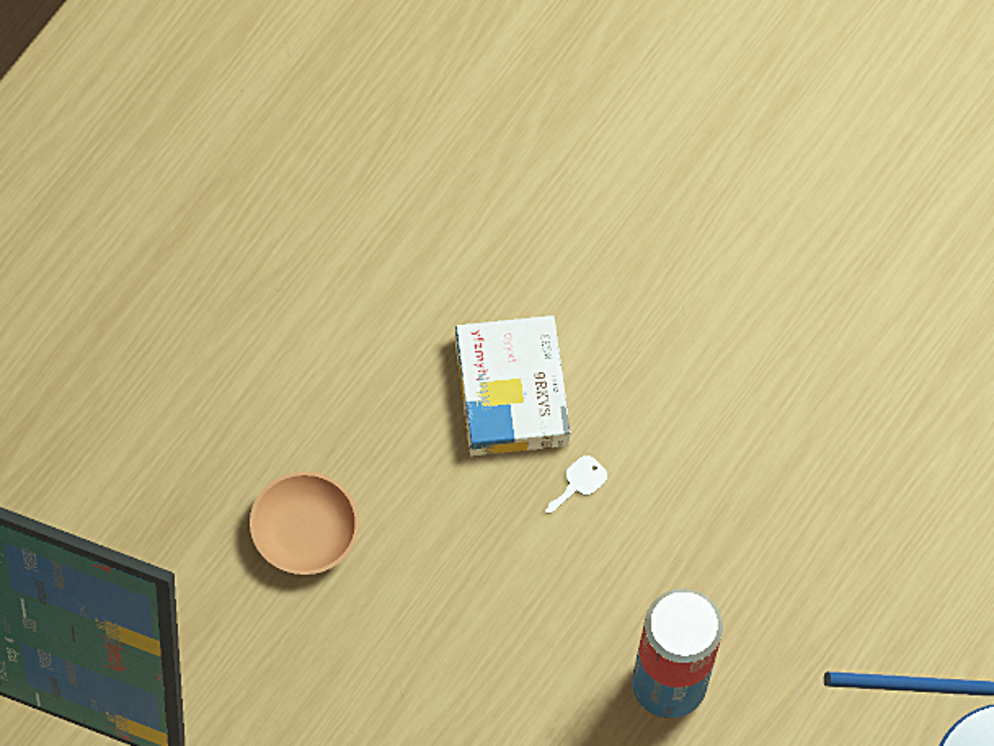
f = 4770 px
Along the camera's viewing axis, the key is 11.1 ft out.
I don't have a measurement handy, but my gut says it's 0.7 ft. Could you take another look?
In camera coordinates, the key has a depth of 11.1 ft.
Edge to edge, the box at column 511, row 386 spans 0.2 ft.
